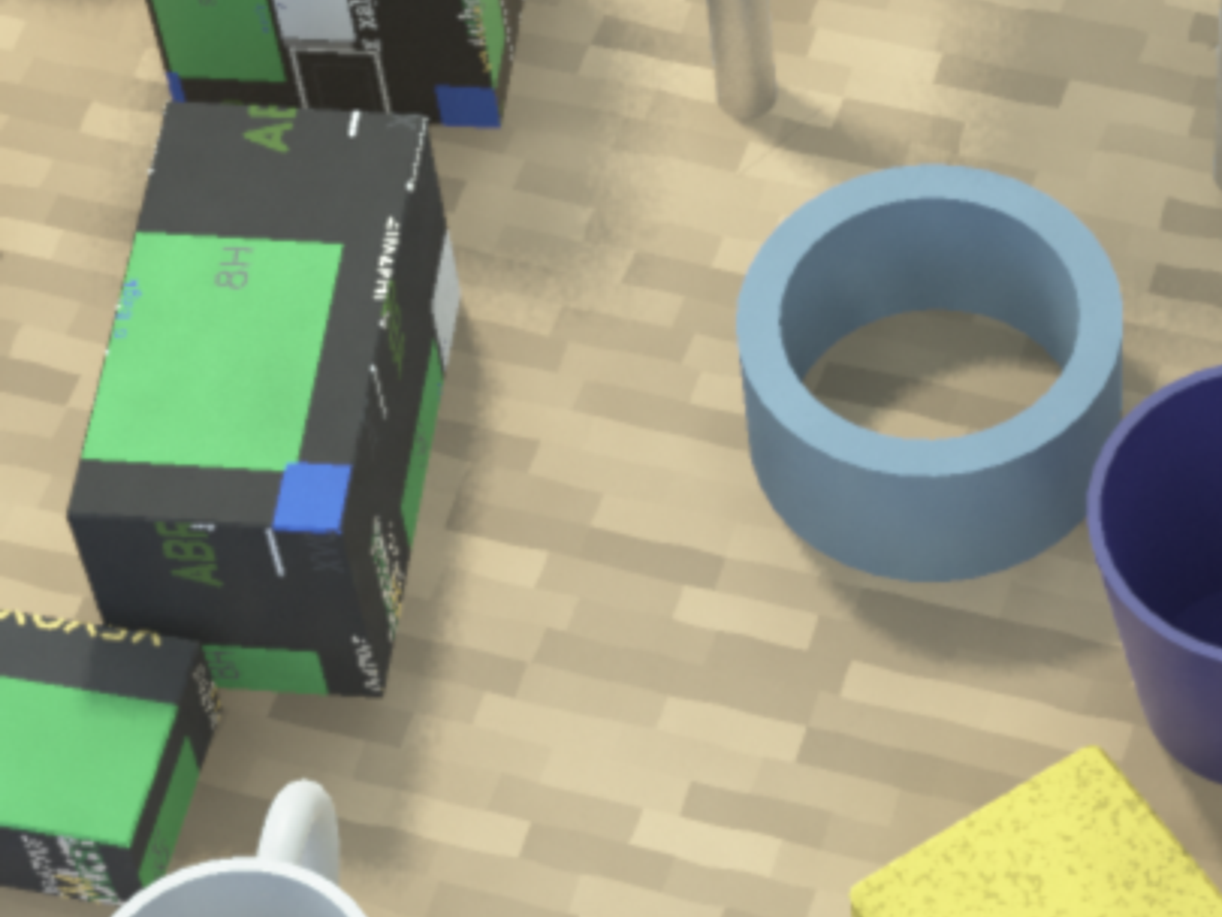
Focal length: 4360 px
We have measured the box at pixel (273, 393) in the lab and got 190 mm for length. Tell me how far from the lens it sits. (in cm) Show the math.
Real size = 19.0 cm (given)
Opposite edges: (211, 676), (319, 110)
Apparent size = sqrt((319 - 211)^2 + (676 - 110)^2) = 576 px
Depth = focal length * real size / apparent size = 4360 * 19.0 / 576 = 143.8 cm
